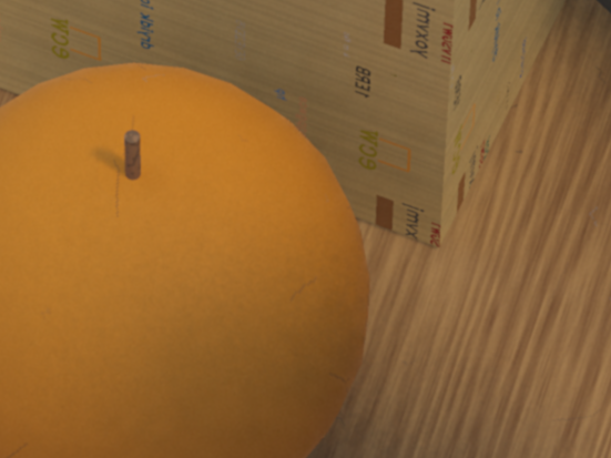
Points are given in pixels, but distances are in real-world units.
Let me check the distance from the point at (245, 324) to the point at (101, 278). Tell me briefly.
2.4 centimetres
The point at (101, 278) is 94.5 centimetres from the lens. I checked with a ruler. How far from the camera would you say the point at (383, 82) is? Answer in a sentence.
The depth is 100.1 centimetres.
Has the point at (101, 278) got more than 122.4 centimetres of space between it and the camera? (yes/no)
No.
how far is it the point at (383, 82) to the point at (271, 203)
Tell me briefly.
5.3 centimetres
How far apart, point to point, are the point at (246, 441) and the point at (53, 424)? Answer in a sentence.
I get 3.3 centimetres.
